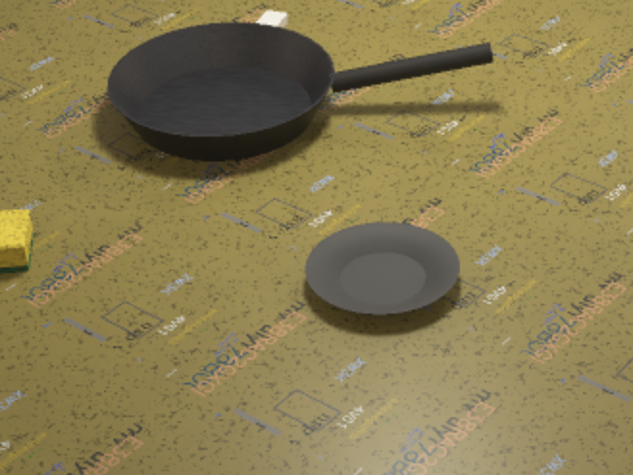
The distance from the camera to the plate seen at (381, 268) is 159 centimetres.
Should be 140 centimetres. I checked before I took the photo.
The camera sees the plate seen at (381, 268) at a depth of 140 centimetres.
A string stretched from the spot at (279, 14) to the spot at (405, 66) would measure 22 centimetres.
